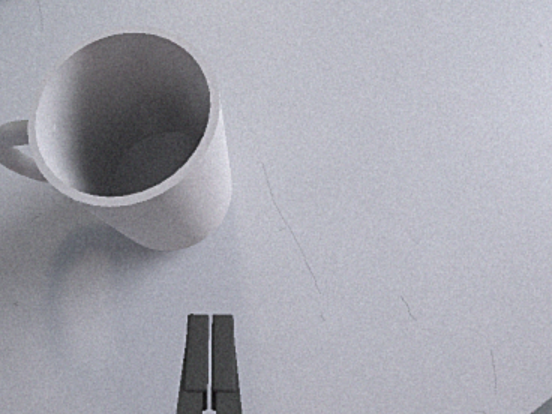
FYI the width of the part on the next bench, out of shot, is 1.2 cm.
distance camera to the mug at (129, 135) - 22.4 cm
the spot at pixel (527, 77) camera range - 26.6 cm
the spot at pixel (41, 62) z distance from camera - 25 cm
